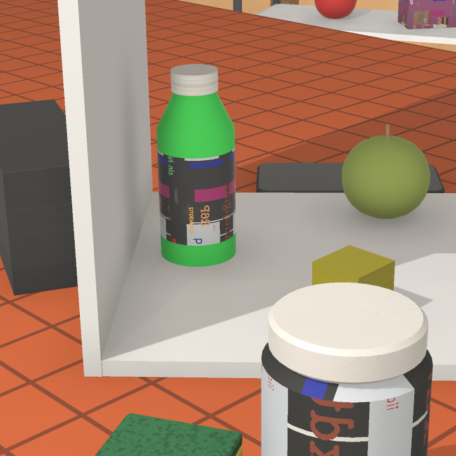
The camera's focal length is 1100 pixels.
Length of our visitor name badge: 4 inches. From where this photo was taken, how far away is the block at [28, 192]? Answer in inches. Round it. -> approximately 27 inches
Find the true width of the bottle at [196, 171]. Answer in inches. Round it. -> approximately 2 inches
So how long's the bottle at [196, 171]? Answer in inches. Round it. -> approximately 5 inches
